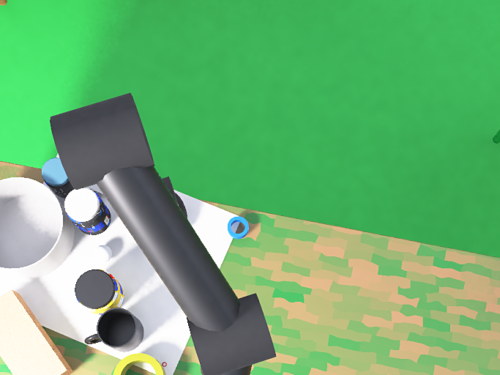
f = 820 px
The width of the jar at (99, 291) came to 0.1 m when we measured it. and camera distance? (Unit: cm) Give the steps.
Physical size = 10.0 cm (from the question)
Edges: (78, 300), (119, 282)
Size in pixels = √((119 - 78)² + (300 - 282)²) = 45 px
Distance from the camera = focal length × physical size / size in pixels = 820 × 10.0 / 45 = 182.2 cm
